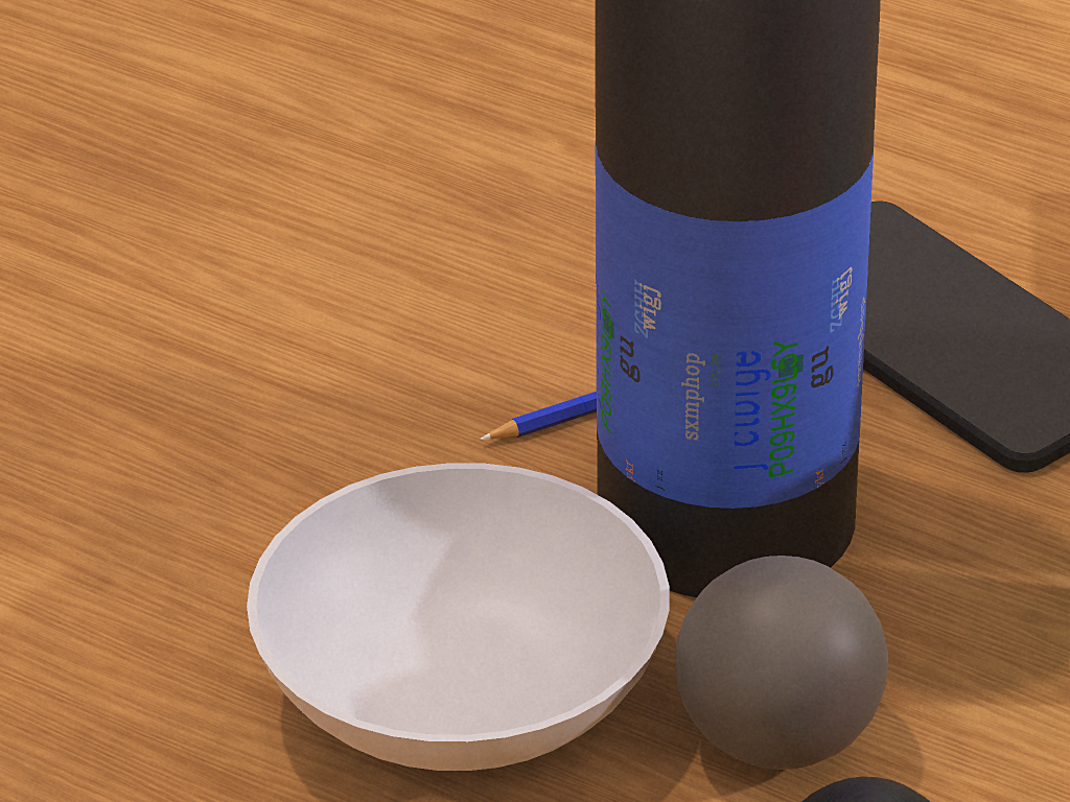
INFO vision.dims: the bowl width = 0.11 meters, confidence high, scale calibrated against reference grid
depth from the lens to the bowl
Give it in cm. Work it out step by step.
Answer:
Physical size = 11.0 cm (your figure)
Opposite edges: (248, 616), (667, 616)
Size in pixels = 667 − 248 = 419 px
Focal length ≈ 3950 px
Distance from the camera = focal length × physical size / size in pixels = 3950 × 11.0 / 419 = 103.7 cm
